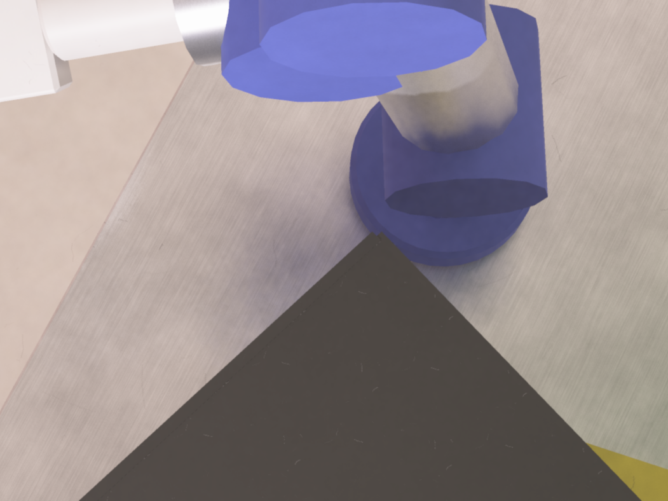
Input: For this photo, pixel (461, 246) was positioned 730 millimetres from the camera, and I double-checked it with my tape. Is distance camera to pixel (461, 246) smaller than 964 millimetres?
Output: Yes.
